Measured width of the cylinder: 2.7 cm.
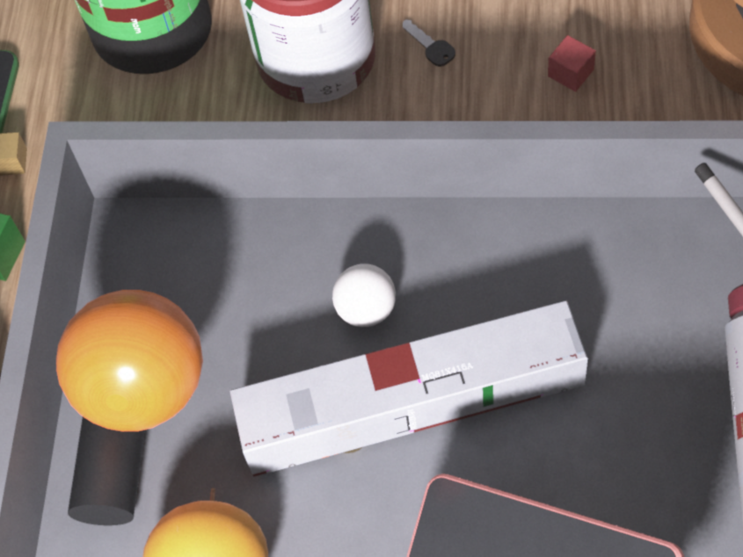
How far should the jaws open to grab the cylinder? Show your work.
Actual size ~ 2.7 cm (given)
Answer: 2.7 cm
